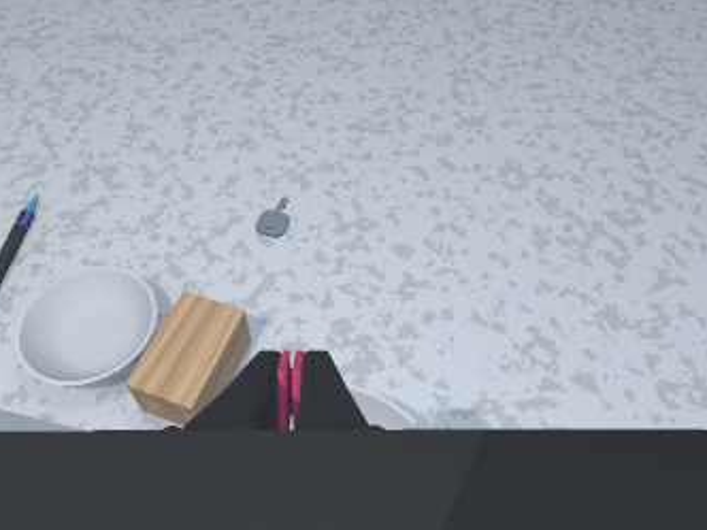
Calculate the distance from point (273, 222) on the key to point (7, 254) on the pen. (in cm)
20.4 cm.

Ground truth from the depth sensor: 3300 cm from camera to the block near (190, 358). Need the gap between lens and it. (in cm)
About 34.2 cm, going by the photo. Is 3300 cm a typo?

